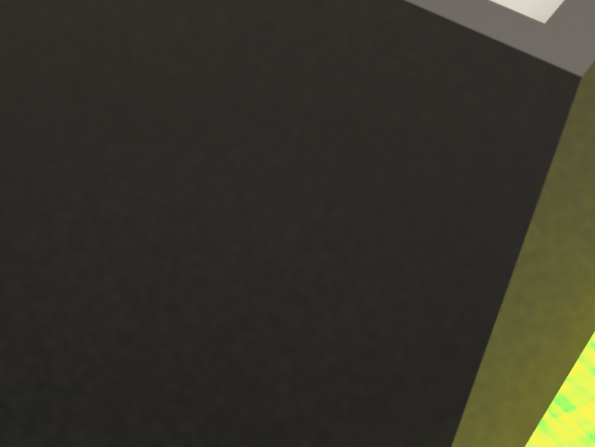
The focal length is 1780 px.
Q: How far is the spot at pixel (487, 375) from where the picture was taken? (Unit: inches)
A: 16.4 inches from the camera.
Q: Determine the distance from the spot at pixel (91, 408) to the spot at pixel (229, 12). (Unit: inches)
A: That's roughly 5.3 inches.
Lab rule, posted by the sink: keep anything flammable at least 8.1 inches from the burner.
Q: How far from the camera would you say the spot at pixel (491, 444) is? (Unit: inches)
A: Roughly 19.3 inches.
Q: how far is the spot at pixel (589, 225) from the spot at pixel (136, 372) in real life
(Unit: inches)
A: About 4.9 inches, straight-line.
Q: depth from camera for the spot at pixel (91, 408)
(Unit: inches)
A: That's 18.4 inches.
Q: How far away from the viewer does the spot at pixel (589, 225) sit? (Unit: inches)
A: Maybe 18.6 inches.
